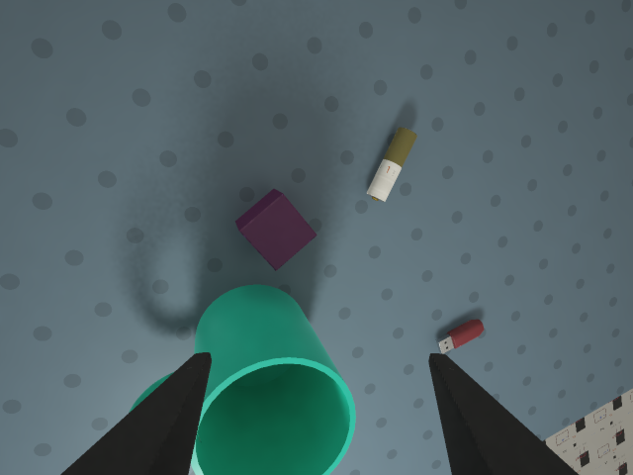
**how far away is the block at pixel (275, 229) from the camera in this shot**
219 millimetres

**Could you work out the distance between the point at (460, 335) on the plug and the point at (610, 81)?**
240 millimetres

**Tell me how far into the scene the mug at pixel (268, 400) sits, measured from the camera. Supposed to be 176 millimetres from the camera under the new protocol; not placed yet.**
253 millimetres

